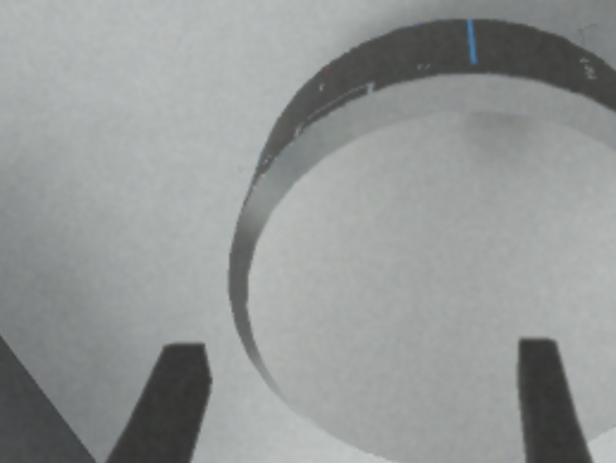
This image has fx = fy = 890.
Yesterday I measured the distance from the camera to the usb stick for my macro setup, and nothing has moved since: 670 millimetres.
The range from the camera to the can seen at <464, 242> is 144 millimetres.
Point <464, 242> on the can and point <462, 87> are 26 millimetres apart.
